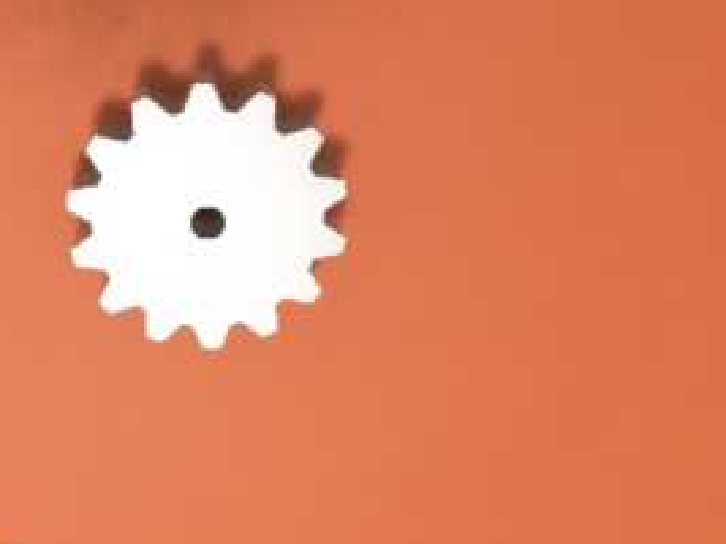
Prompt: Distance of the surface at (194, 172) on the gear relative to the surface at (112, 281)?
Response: 0.9 inches

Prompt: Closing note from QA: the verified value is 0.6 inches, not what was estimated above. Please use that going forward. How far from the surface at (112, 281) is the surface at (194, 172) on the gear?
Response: 0.6 inches

